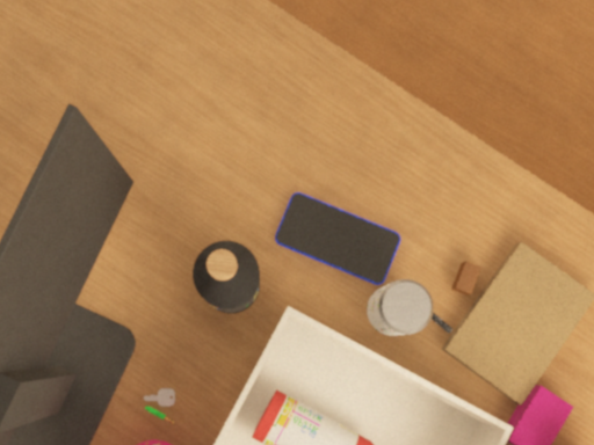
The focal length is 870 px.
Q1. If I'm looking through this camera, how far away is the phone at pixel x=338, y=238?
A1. 46 in

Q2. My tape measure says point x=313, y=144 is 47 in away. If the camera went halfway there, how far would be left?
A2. 23.5 in

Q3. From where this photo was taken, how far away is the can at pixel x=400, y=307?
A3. 41.1 in

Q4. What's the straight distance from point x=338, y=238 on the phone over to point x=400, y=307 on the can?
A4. 6.4 in

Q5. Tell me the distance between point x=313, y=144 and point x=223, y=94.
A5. 5.6 in

